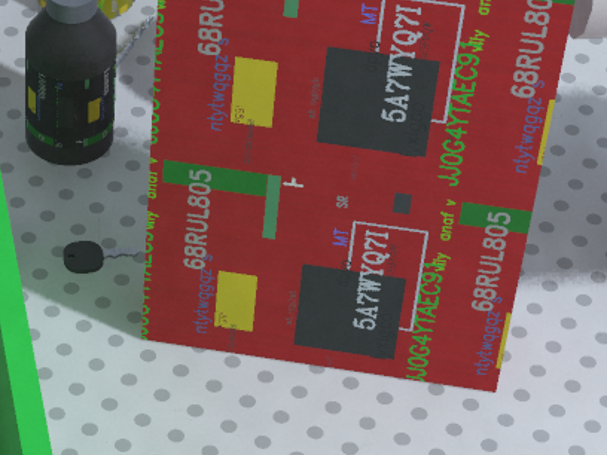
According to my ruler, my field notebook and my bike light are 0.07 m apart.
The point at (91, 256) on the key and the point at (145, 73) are 0.16 m apart.
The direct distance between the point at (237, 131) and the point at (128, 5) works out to 0.33 m.
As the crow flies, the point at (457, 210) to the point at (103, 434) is 0.23 m.
